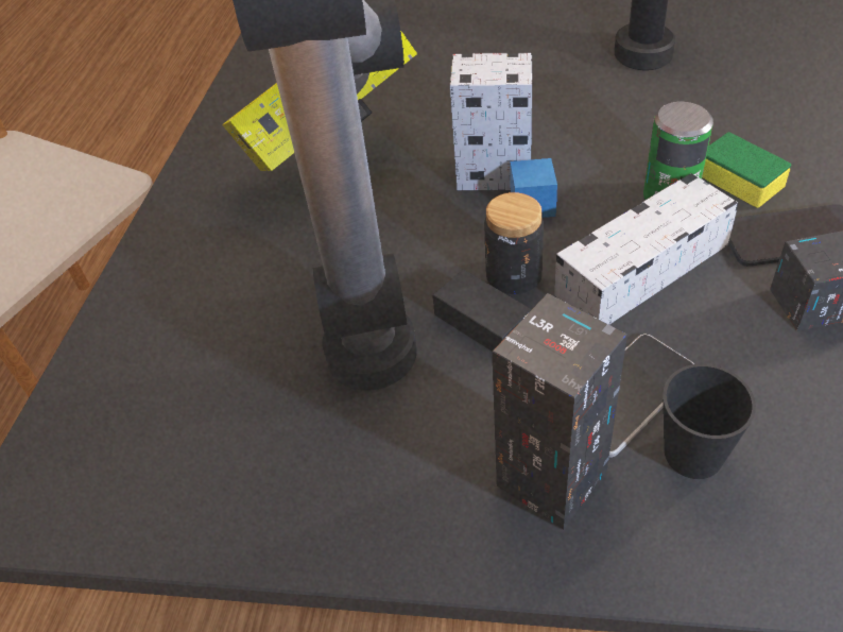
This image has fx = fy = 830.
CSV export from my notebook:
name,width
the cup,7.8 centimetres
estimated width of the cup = 7.8 centimetres
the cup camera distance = 76.7 centimetres
